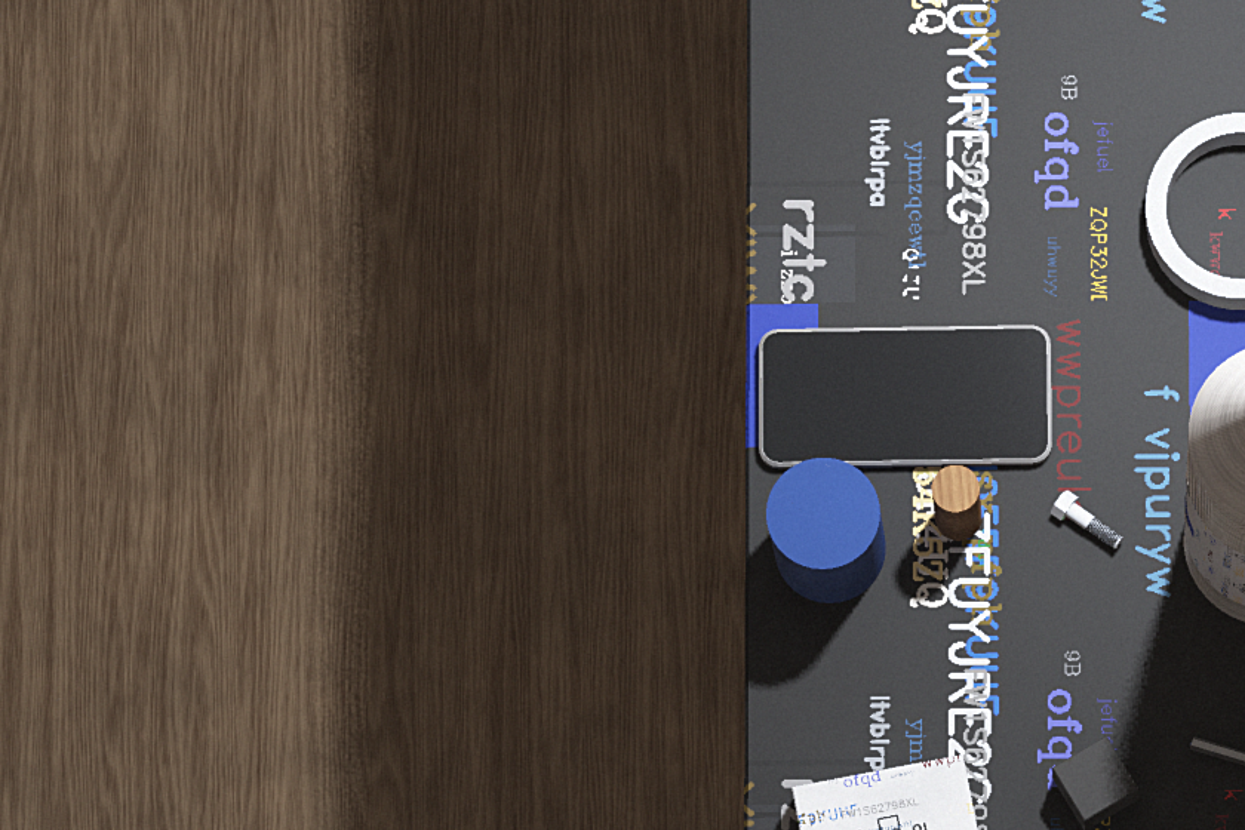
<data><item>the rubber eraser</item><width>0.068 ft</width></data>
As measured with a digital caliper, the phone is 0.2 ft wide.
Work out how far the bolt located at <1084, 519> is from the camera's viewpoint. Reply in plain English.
In camera coordinates, the bolt located at <1084, 519> has a depth of 9.4 ft.
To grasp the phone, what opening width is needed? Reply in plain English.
The span of the phone from edge to edge is 0.2 ft.
